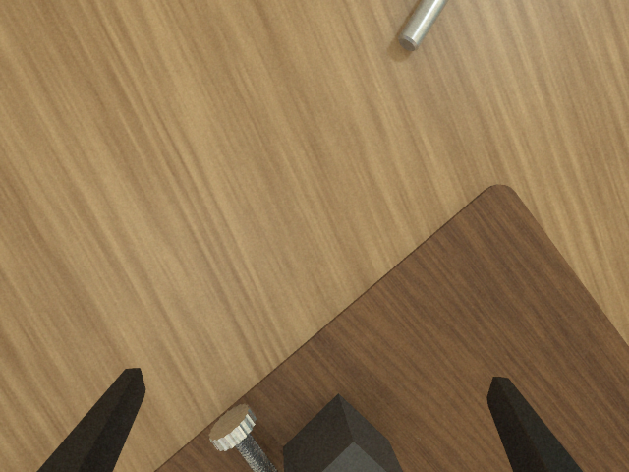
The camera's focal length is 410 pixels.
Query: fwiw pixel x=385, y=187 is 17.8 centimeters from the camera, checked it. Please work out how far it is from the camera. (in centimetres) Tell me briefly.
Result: The camera sees pixel x=385, y=187 at a depth of 17.8 centimeters.
